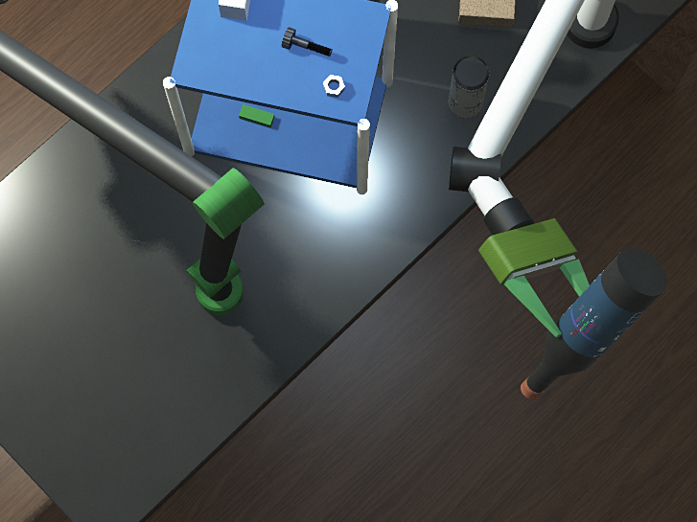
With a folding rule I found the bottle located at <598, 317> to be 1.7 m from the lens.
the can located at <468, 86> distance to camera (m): 1.9
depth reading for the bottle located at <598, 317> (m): 1.7
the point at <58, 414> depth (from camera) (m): 1.9
